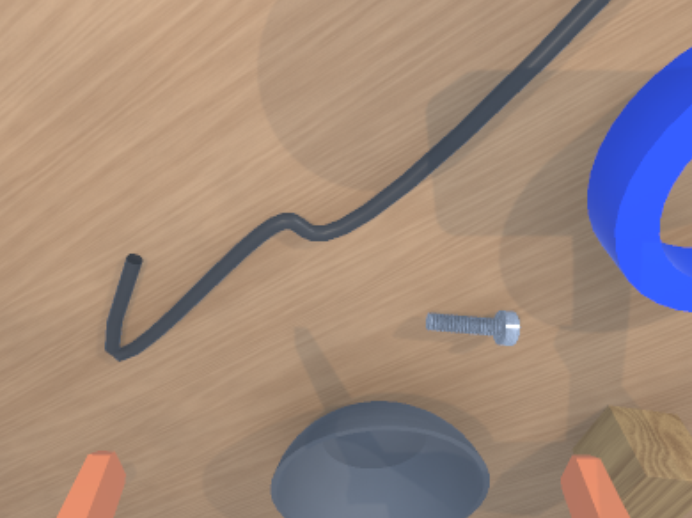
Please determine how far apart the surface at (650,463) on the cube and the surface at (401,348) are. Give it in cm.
13.1 cm or so.
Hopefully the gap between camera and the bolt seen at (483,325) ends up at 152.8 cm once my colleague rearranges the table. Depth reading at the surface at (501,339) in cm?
About 23 cm.
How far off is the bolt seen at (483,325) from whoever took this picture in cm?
Close to 22.9 cm.
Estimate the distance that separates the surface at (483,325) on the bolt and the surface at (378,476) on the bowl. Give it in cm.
About 12.9 cm apart.
